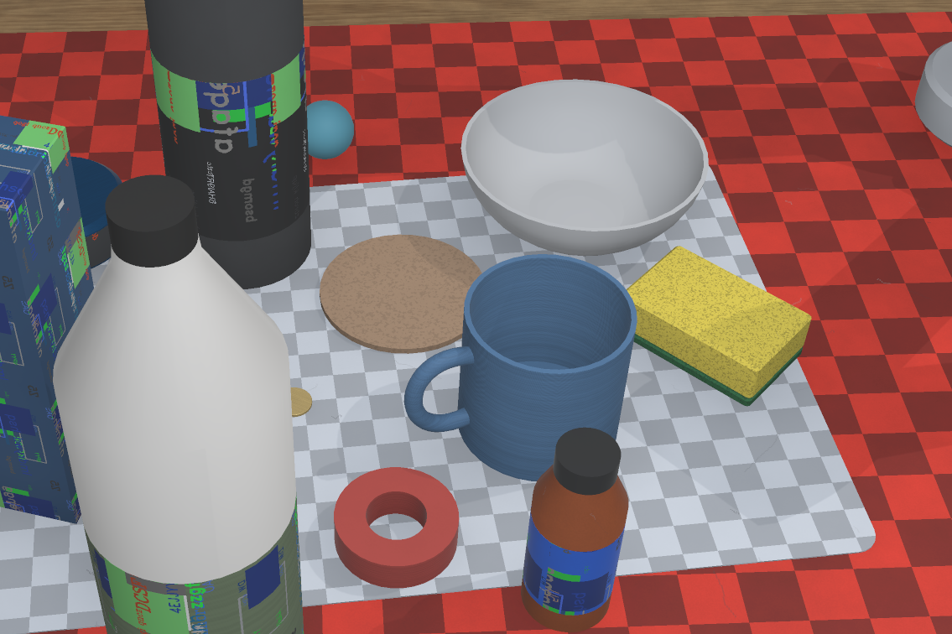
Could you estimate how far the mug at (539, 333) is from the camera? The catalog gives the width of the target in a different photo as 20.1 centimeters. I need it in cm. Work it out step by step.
Physical size ≈ 10.0 cm
Edges: (463, 321), (621, 410)
Size in pixels = √((621 − 463)² + (410 − 321)²) = 181 px
Focal length ≈ 1480 px
Depth = focal length × physical size / size in pixels = 1480 × 10.0 / 181 = 81.8 cm
